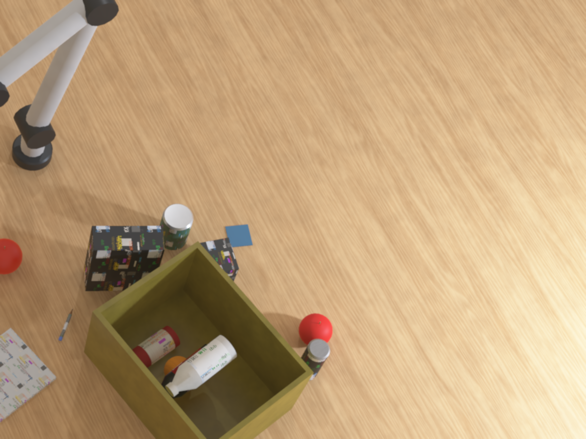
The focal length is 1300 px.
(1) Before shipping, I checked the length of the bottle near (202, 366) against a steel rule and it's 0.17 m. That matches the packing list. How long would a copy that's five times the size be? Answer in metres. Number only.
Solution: 0.85
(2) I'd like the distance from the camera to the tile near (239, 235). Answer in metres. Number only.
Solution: 3.22
